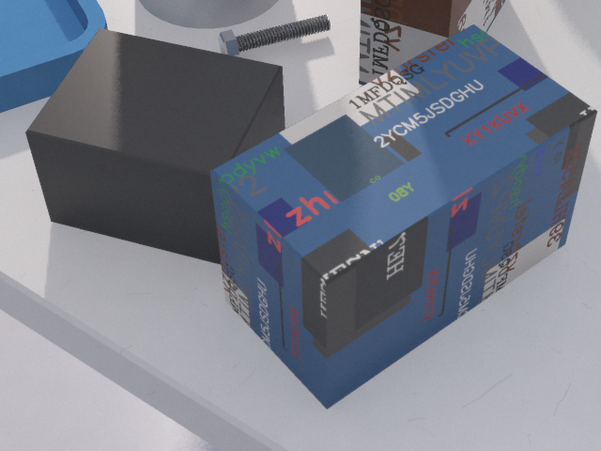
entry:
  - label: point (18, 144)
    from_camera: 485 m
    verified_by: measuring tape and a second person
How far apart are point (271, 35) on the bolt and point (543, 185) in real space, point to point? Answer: About 174 millimetres.
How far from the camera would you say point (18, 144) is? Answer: 485 m can't be right. It looks like about 485 millimetres.
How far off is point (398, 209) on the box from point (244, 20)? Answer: About 209 millimetres, straight-line.
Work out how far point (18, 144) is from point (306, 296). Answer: roughly 188 millimetres
